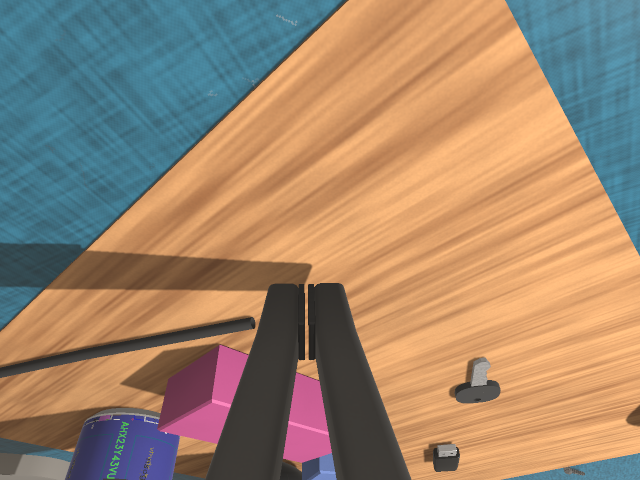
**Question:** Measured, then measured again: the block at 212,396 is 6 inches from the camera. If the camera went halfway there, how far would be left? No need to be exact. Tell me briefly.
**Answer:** It works out to 3 inches.

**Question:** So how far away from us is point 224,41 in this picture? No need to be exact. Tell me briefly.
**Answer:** In camera coordinates, point 224,41 has a depth of 3 inches.

